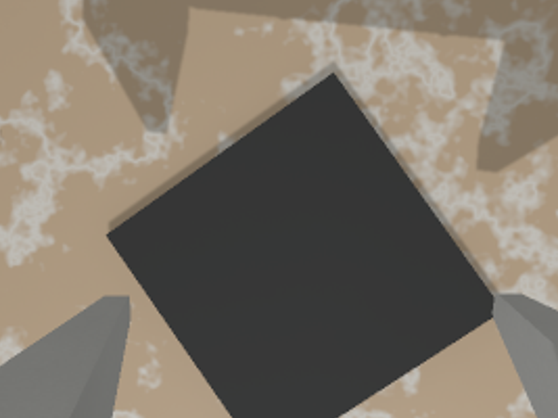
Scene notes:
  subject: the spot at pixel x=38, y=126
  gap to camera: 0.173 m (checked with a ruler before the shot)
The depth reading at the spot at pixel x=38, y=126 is 0.173 m.
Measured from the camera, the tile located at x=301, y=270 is 0.17 m away.
